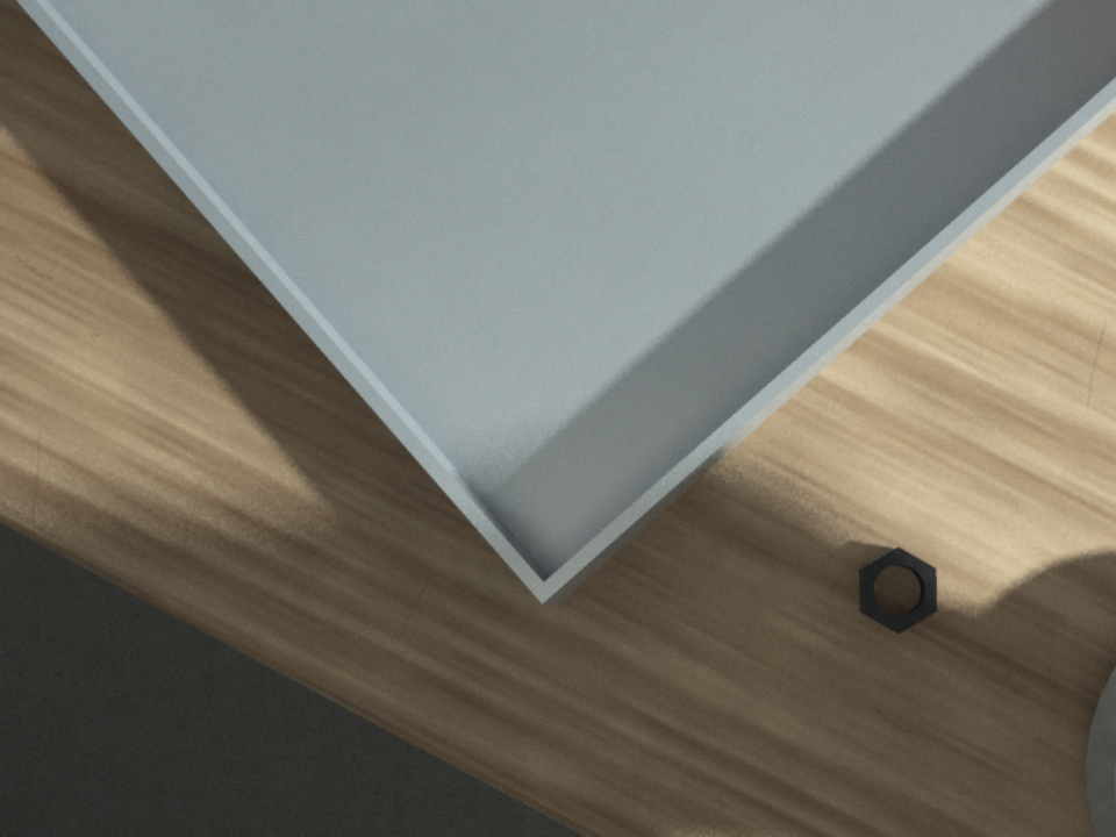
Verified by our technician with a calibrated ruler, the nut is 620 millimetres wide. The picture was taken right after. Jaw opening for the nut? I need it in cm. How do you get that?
620 millimetres can't be right, so I'll go by the picture.
Distance ≈ 35.2 cm
Edges: (859, 590), (936, 590)
Size in pixels = 936 - 859 = 77 px
Focal length ≈ 1640 px
Actual size = distance * size in pixels / focal length = 35.2 * 77 / 1640 = 1.7 cm
